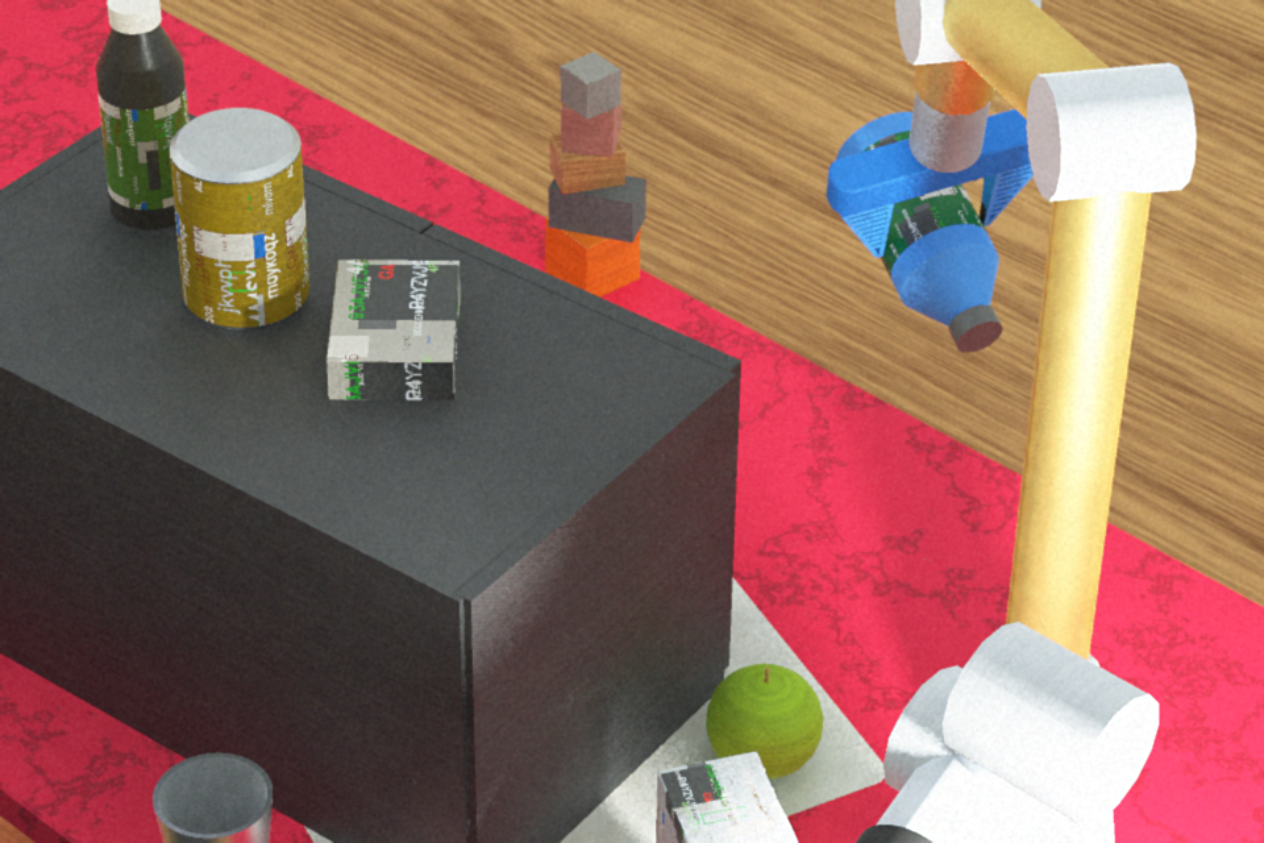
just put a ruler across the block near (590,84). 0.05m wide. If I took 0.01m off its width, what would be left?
0.04m
